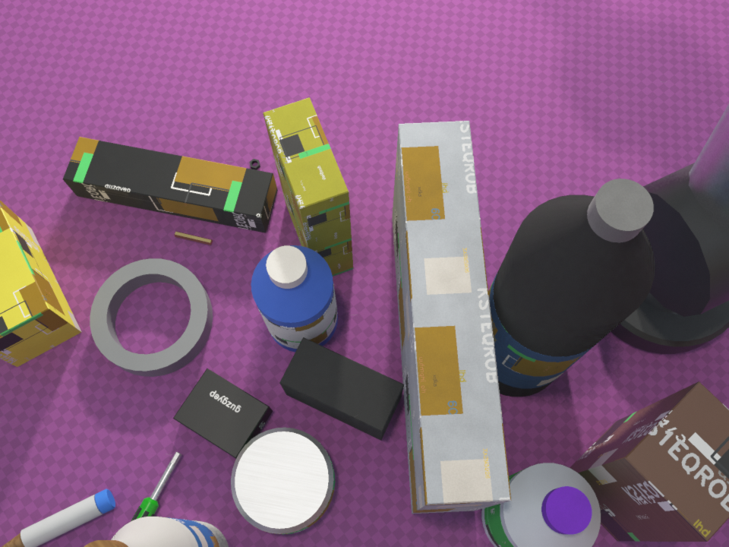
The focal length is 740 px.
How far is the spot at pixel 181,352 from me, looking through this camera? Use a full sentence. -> The z-distance from the camera to the spot at pixel 181,352 is 653 millimeters.
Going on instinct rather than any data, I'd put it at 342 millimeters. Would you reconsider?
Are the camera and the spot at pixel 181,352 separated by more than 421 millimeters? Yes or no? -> Yes.
